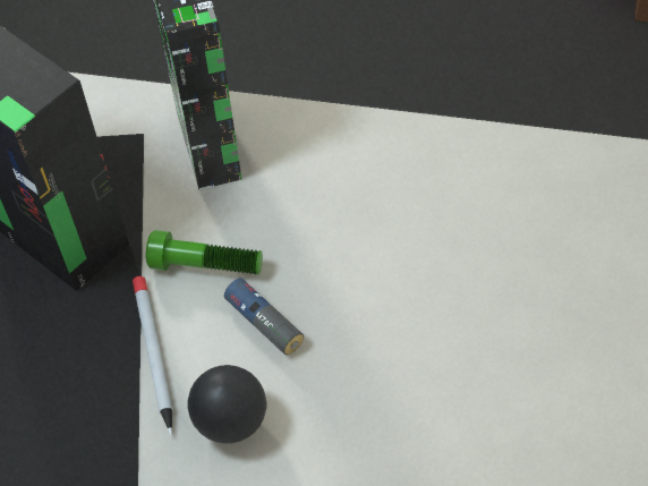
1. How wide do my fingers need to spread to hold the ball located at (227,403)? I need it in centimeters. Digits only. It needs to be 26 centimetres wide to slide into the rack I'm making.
5
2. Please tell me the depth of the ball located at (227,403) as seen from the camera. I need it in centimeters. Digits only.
84
